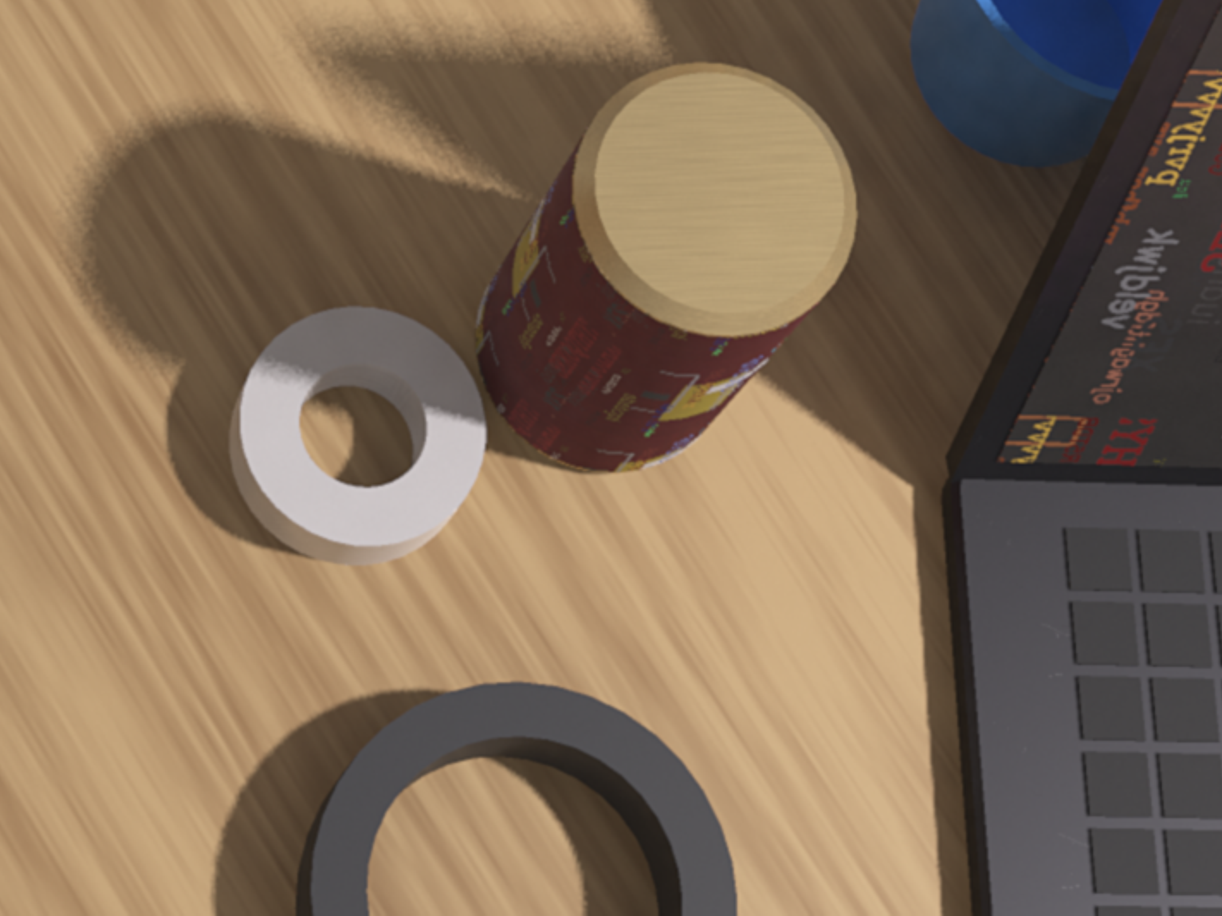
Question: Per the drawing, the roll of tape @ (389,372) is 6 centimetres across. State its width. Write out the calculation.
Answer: Physical size = 6.0 cm (as stated)
So the width is 6.0 cm.
